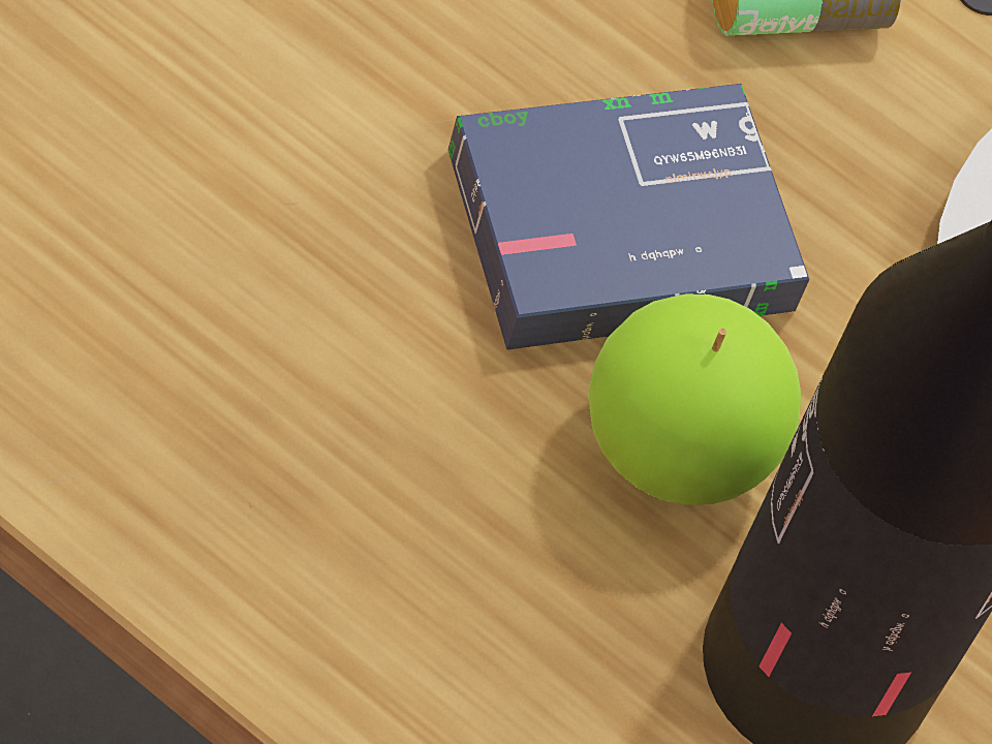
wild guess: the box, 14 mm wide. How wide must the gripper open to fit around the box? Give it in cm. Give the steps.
Depth ≈ 115.2 cm
Edges: (472, 234), (778, 193)
Apparent span = sqrt((778 - 472)^2 + (234 - 193)^2) = 309 px
Focal length ≈ 3390 px
Actual span = depth * apparent span / focal length = 115.2 * 309 / 3390 = 10.5 cm
